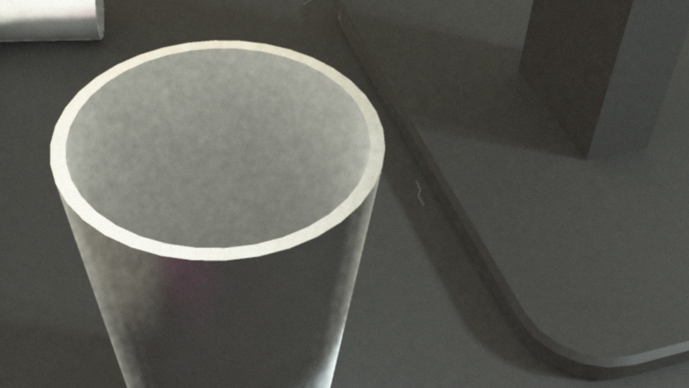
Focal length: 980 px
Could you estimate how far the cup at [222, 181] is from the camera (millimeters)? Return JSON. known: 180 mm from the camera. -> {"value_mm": 180}
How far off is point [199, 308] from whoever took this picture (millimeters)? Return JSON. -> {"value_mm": 137}
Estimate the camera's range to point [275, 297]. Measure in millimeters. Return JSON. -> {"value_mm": 139}
